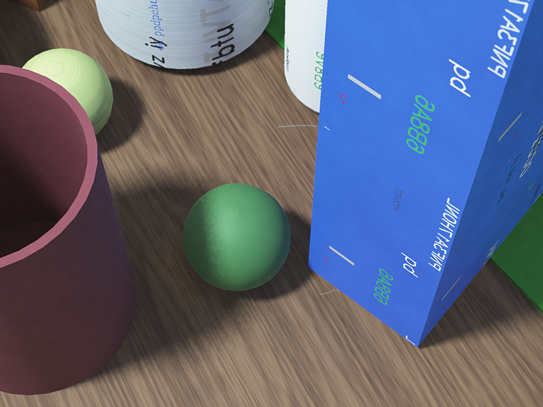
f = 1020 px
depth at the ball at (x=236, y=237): 0.366 m
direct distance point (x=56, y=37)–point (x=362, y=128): 0.211 m
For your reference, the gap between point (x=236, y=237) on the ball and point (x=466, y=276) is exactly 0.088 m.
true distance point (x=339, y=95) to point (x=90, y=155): 0.078 m
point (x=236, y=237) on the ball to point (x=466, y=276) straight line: 0.088 m
